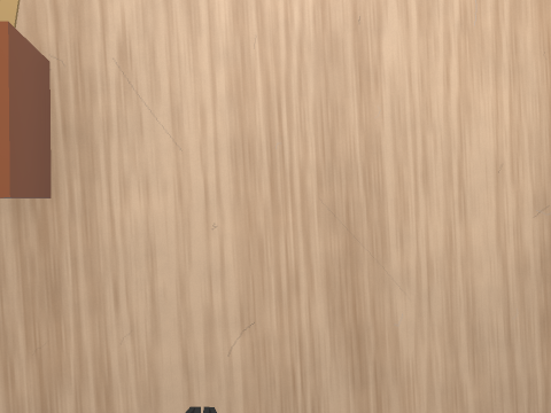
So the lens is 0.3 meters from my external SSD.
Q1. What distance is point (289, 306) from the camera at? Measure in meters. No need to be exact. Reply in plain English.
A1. The camera is 0.29 meters from point (289, 306).

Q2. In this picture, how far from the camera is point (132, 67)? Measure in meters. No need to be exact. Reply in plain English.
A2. The camera is 0.27 meters from point (132, 67).

